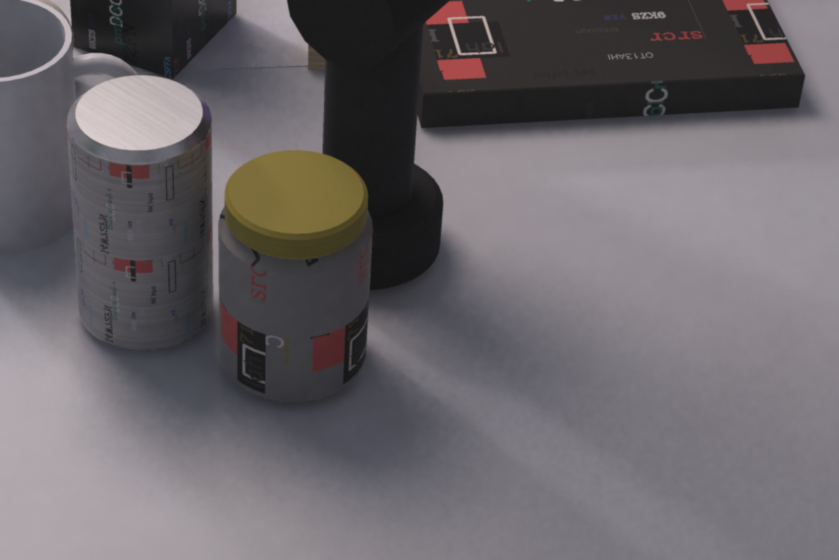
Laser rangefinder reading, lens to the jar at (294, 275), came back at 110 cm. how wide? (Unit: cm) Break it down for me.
Depth = 110.0 cm, as given
Endpoints: (219, 276), (370, 276)
Span in pixels = 370 - 219 = 151 px
Focal length ≈ 2180 px
Real span = depth · span in pixels / focal length = 110.0 · 151 / 2180 = 7.6 cm
